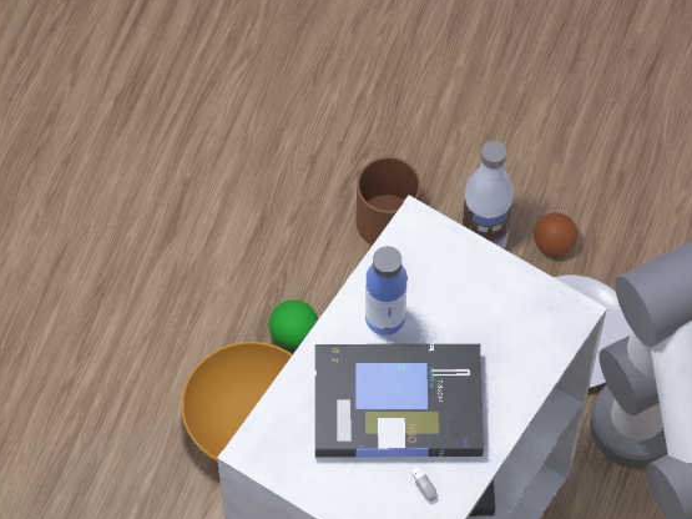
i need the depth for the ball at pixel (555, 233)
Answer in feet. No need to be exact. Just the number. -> 10
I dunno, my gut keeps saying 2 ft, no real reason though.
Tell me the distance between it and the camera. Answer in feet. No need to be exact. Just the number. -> 10
